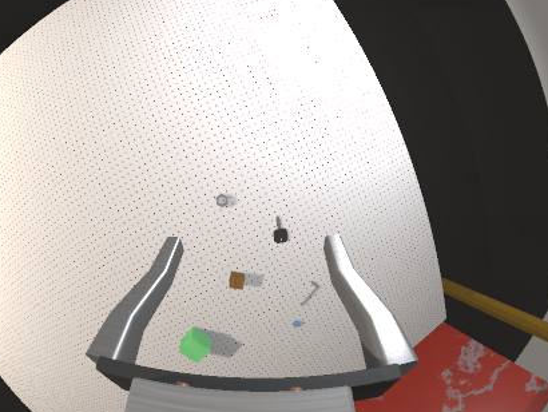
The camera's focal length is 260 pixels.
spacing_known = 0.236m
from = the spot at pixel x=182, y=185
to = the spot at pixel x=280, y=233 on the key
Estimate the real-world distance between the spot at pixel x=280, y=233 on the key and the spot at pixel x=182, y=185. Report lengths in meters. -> 0.236m
